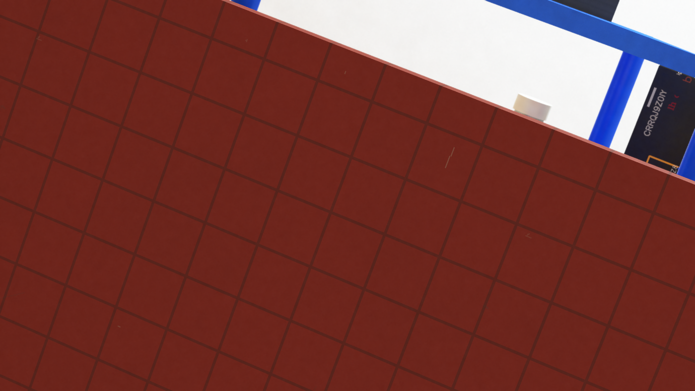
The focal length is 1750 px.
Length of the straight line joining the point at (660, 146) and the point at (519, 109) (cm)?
14.4

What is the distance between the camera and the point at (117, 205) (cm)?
90.2

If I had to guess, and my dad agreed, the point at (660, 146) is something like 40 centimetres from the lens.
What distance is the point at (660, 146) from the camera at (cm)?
132.5

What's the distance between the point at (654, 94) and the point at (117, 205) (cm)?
55.5

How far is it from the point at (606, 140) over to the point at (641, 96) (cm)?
295.3

